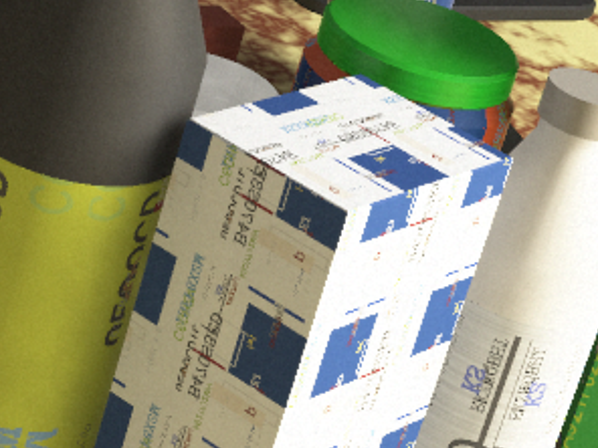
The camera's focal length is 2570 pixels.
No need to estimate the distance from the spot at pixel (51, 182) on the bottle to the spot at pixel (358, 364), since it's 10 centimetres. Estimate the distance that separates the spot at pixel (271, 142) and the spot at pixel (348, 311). 5 centimetres
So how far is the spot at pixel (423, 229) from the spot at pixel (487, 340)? 6.8 centimetres
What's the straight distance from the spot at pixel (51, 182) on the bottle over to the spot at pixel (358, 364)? 10 centimetres
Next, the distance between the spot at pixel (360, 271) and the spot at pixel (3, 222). 9.8 centimetres
